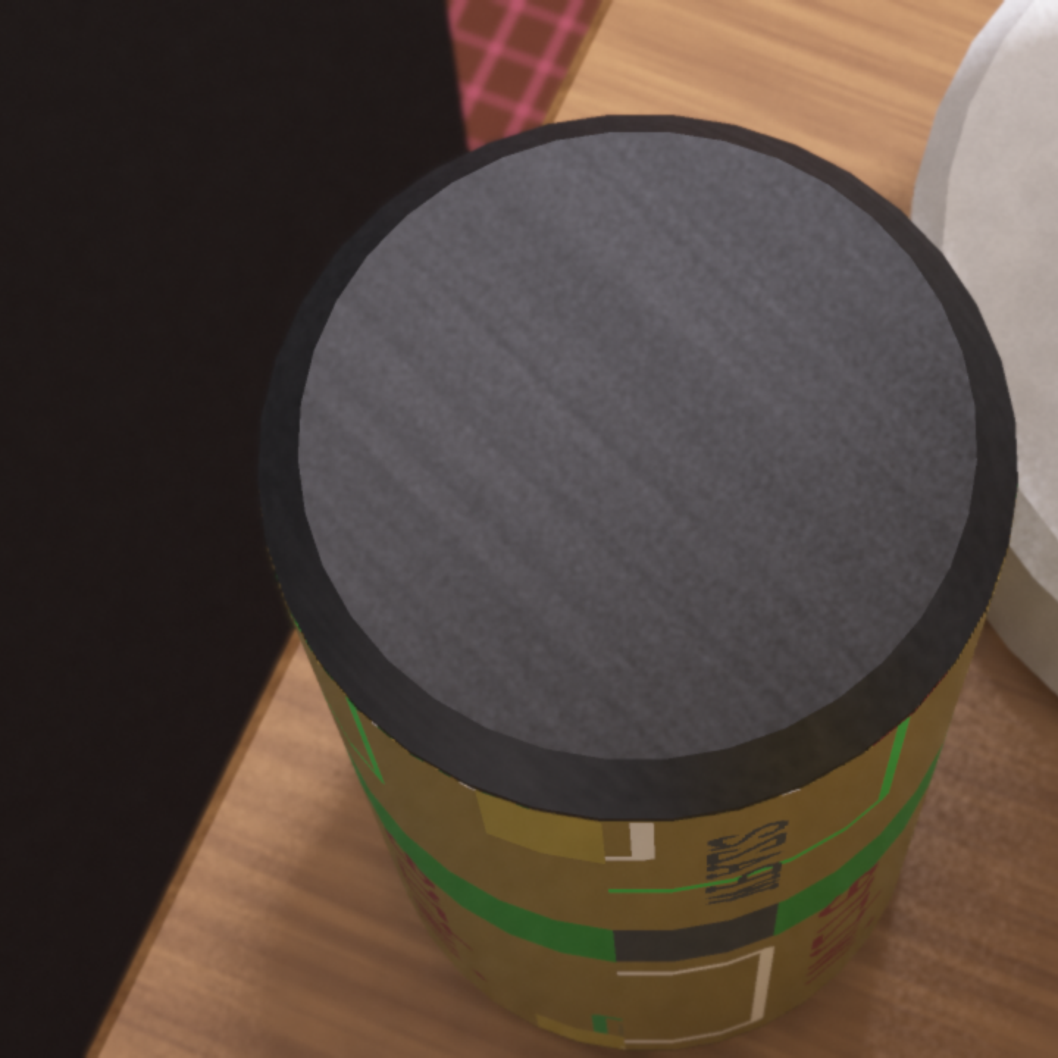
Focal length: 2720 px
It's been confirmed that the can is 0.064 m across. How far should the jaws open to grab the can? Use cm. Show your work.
Physical span ≈ 6.4 cm (your figure)
So the width is 6.4 cm.
